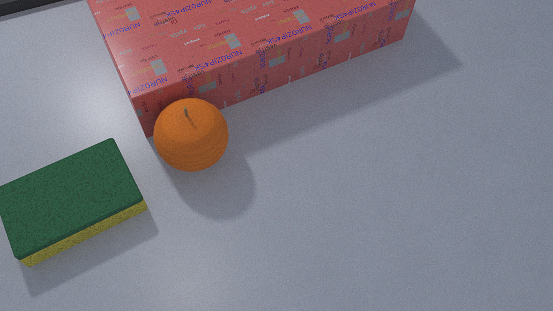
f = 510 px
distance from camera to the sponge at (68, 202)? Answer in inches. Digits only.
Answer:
15.3
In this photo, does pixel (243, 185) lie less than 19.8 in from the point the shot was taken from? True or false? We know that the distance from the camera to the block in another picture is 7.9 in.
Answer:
true
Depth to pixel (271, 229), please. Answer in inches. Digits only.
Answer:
16
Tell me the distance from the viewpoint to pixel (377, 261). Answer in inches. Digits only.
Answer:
15.6
